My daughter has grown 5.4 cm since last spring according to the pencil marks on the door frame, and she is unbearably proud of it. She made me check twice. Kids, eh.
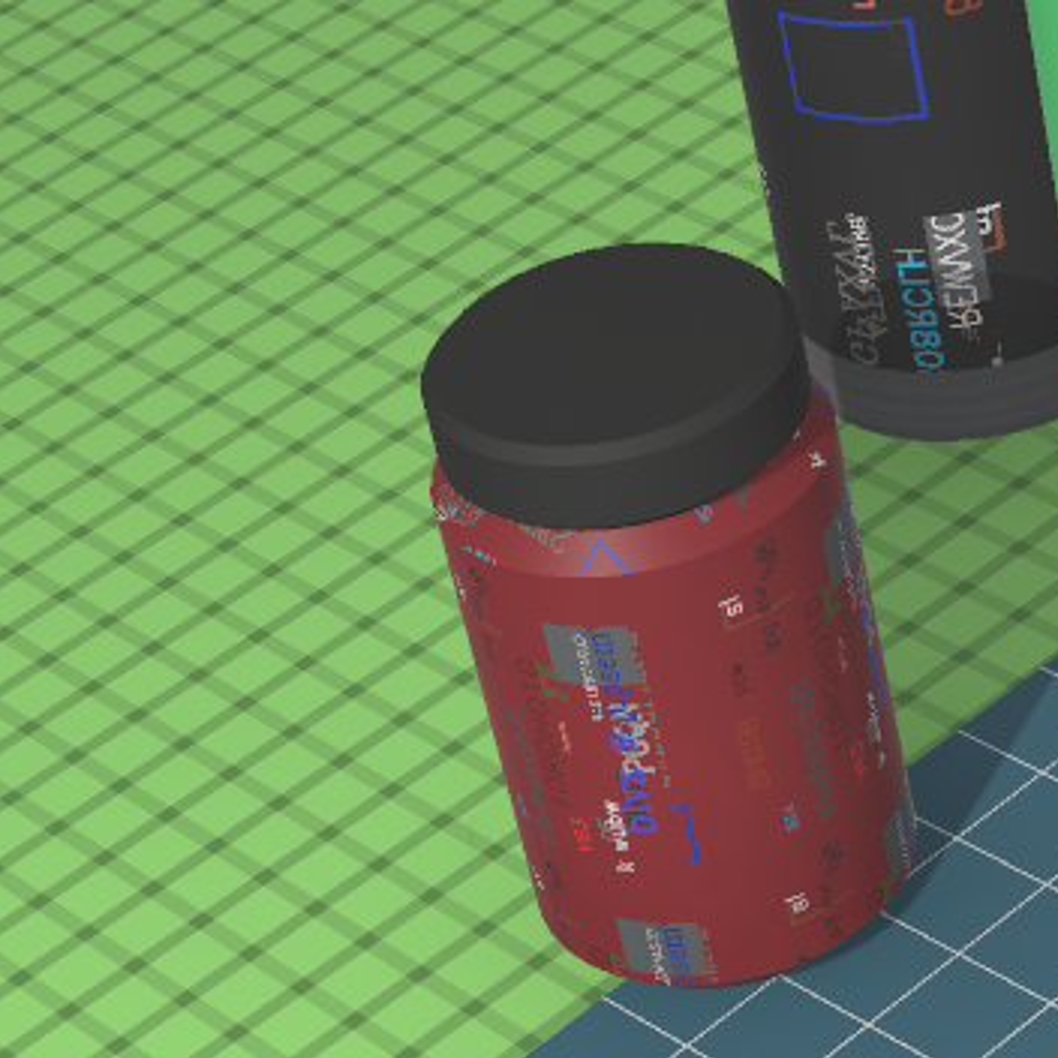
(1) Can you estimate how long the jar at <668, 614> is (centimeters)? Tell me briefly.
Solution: Roughly 11.4 cm.
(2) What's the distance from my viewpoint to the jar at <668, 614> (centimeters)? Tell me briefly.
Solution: It's 71.1 cm away.
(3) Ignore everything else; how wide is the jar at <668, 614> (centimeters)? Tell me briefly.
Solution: Just about 6 cm.
